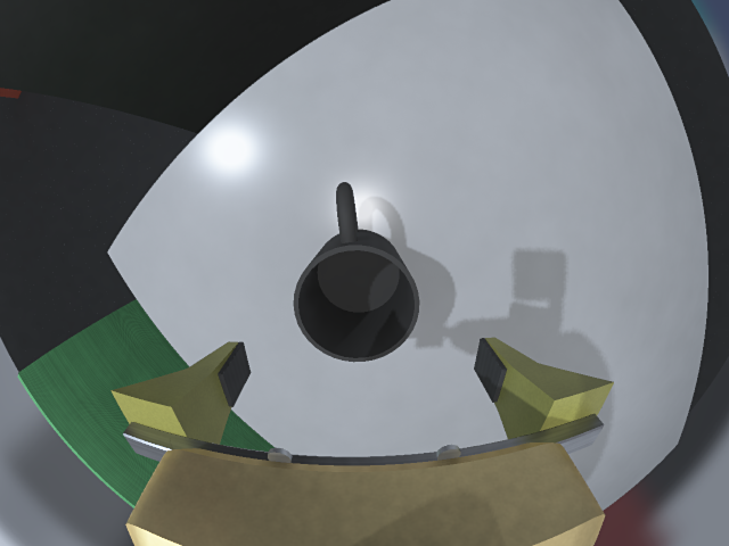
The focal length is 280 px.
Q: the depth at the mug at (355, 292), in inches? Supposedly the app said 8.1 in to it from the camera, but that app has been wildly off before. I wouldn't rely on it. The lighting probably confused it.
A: 9.5 in
